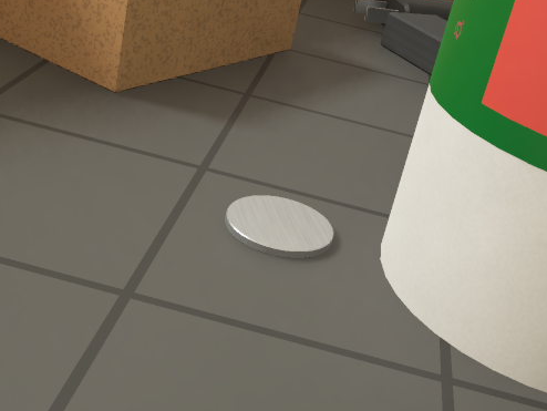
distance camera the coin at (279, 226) roughly 18.6 cm
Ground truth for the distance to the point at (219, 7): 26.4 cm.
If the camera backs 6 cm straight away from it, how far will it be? 32.4 cm
